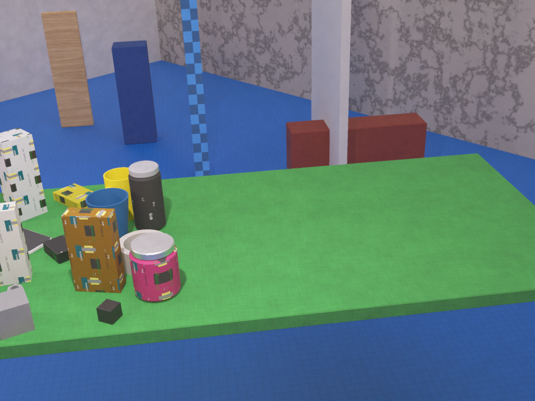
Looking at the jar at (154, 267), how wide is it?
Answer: About 85 millimeters.
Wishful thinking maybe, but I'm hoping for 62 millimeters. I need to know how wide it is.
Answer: 85 millimeters wide.
